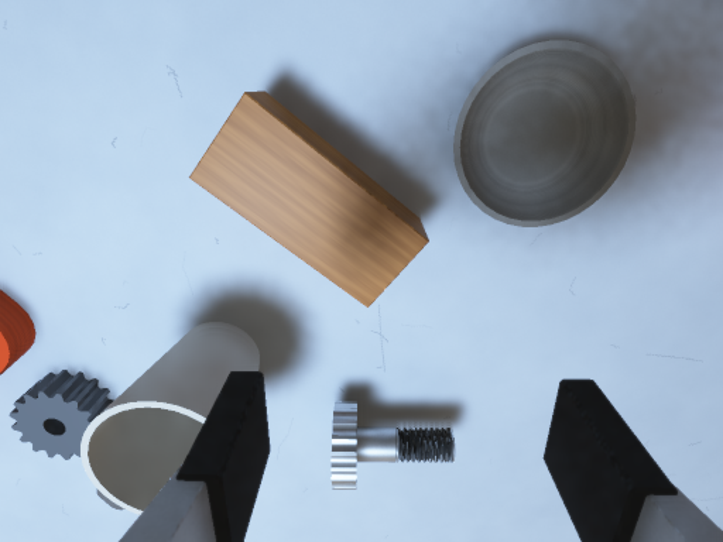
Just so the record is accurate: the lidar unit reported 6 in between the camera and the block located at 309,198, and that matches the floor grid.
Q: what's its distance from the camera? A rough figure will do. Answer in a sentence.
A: You said it's 6 in.
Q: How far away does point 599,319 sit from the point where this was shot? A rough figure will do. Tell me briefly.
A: Depth: 8 in.
